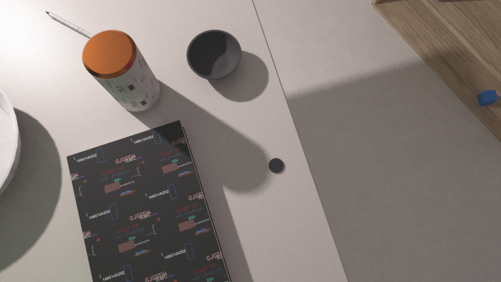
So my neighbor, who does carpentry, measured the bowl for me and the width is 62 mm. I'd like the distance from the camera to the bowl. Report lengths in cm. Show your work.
Physical span ≈ 6.2 cm, as given
Edges: (186, 54), (241, 54)
Apparent span = 241 - 186 = 55 px
Focal length ≈ 360 px
Distance = focal length · physical span / apparent span = 360 · 6.2 / 55 = 40.6 cm
